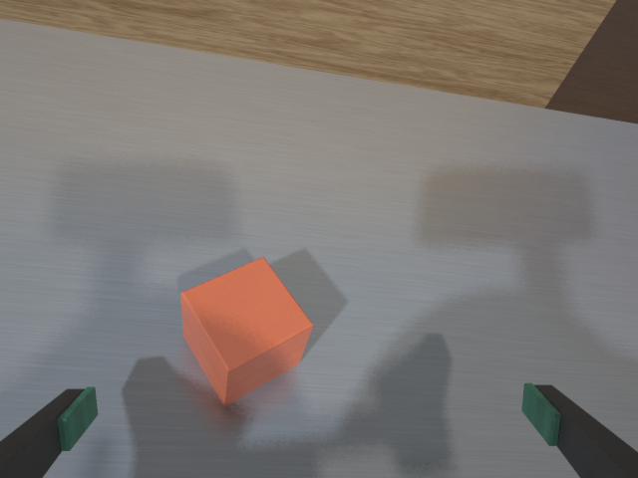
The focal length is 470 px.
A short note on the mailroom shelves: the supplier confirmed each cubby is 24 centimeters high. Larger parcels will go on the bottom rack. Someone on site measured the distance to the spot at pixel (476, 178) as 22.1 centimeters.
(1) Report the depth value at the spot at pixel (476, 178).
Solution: 22.1 centimeters.
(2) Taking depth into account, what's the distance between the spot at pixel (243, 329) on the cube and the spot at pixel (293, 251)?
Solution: 5.6 centimeters.
